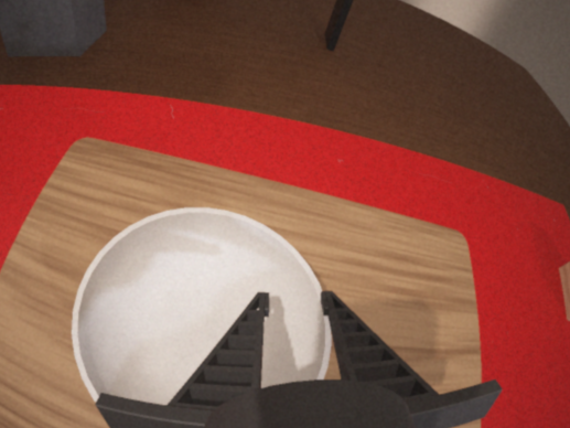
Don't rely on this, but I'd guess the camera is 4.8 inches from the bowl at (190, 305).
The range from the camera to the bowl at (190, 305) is 6.3 inches.
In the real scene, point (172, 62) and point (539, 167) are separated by 107.4 inches, point to point.
